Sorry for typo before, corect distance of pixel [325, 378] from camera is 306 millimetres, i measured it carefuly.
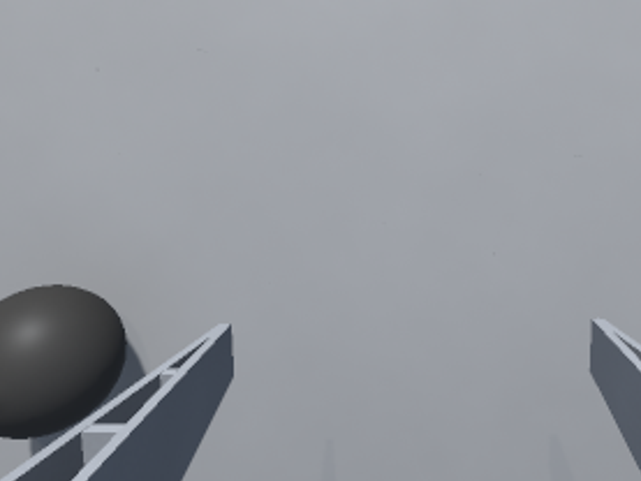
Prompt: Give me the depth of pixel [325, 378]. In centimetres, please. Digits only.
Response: 30.6

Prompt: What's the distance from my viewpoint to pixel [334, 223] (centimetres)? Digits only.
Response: 28.4

